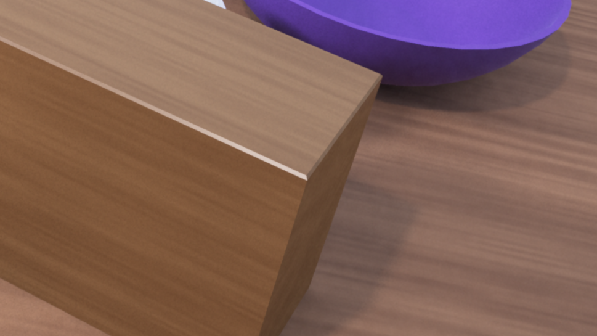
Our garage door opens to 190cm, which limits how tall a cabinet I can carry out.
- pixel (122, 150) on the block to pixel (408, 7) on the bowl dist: 26.5cm
